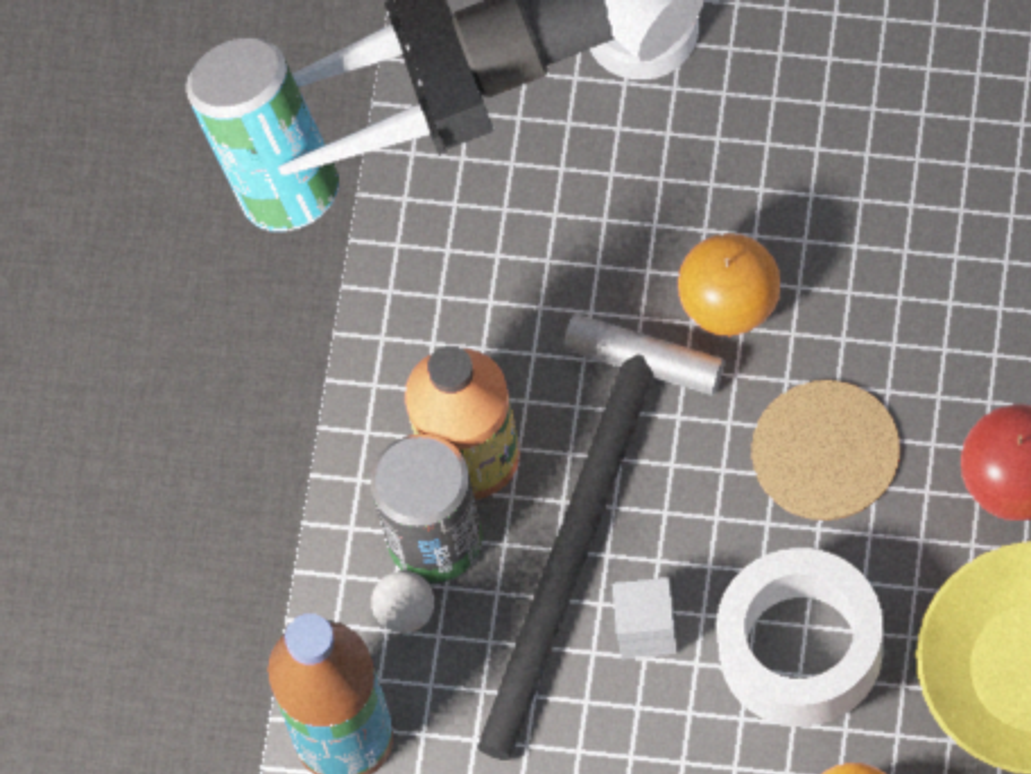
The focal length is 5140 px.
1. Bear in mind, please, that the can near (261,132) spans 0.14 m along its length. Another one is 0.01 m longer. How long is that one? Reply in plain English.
It works out to 0.15 m.
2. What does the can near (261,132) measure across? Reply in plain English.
0.07 m
